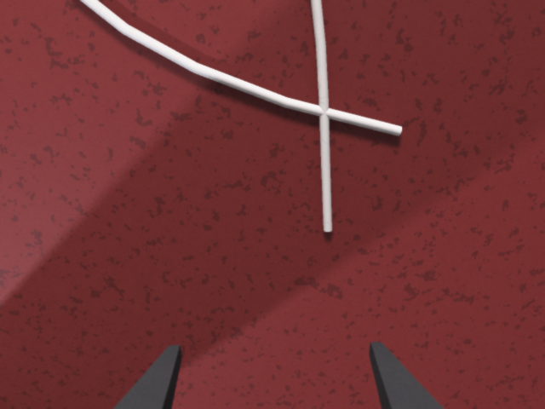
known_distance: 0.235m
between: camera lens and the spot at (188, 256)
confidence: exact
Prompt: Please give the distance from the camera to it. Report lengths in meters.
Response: 0.235m

